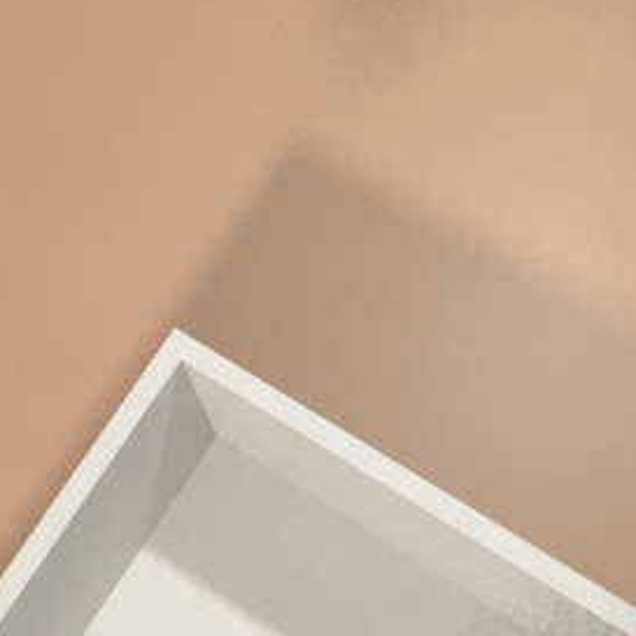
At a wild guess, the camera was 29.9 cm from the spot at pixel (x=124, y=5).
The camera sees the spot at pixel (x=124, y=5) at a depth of 35.9 cm.
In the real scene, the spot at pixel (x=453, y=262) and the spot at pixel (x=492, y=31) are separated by 8 cm, point to point.
